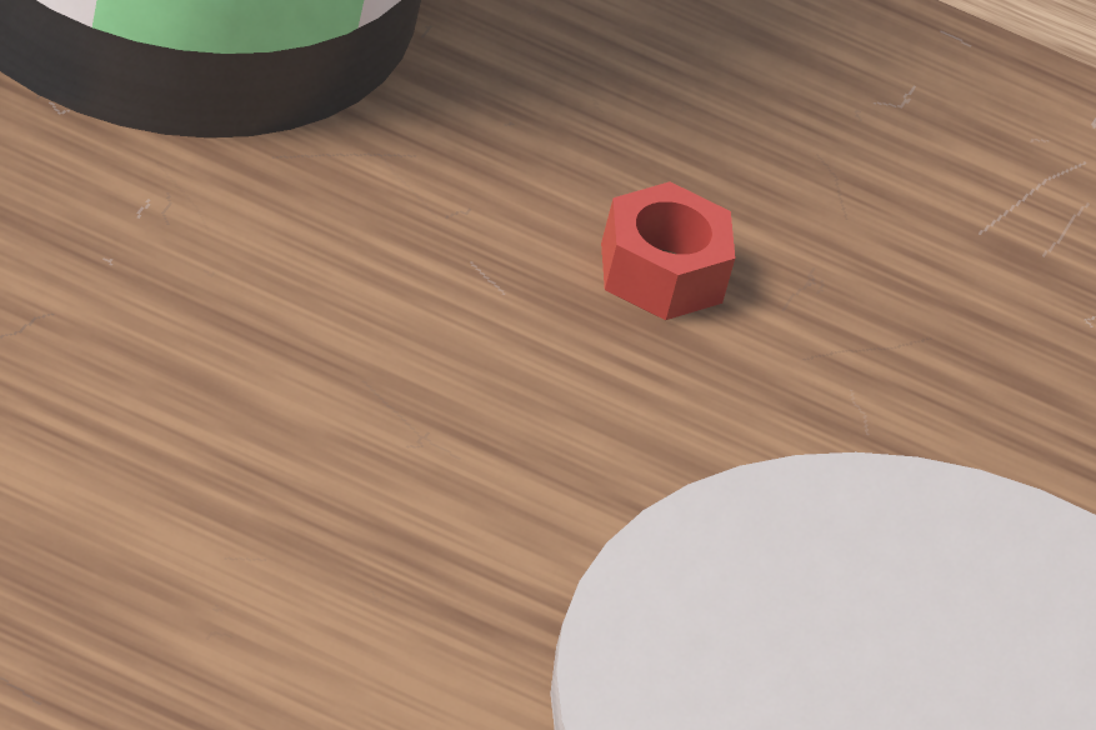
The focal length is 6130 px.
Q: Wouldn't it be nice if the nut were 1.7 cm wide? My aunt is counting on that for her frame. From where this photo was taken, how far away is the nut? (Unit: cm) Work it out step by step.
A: Real size ≈ 1.8 cm
Edge pixels: (603, 233), (731, 267)
Size in pixels = sqrt((731 - 603)^2 + (267 - 233)^2) = 132 px
Depth = focal length * real size / size in pixels = 6130 * 1.8 / 132 = 83.6 cm
